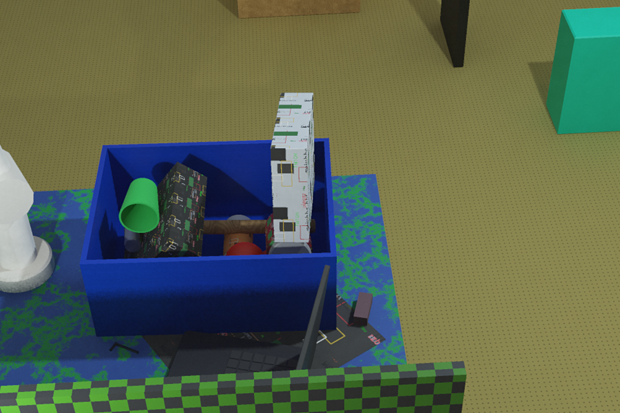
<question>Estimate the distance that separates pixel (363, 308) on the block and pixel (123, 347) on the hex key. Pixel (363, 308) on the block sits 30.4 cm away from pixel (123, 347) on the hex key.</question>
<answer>30.4 cm</answer>
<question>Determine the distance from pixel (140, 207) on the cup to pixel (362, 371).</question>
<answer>53.1 cm</answer>
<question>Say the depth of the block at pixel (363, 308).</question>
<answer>131.8 cm</answer>
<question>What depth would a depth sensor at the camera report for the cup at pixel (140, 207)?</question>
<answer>134.5 cm</answer>
